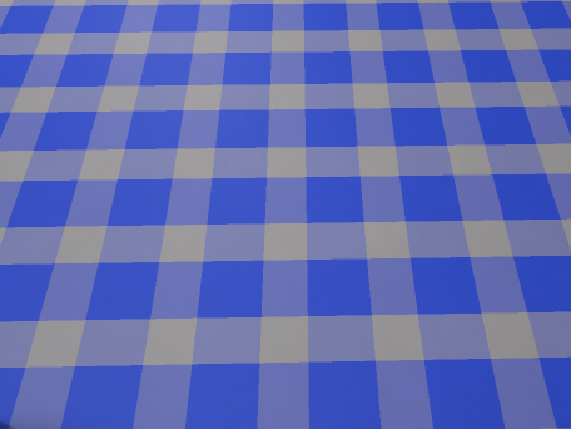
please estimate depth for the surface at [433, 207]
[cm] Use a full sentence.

The distance from the camera to the surface at [433, 207] is 18.8 cm.

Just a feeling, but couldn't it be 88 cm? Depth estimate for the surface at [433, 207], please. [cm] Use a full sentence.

The camera is separated from the surface at [433, 207] by 18.8 cm.

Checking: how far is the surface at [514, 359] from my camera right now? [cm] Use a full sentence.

The range from the camera to the surface at [514, 359] is 15.4 cm.

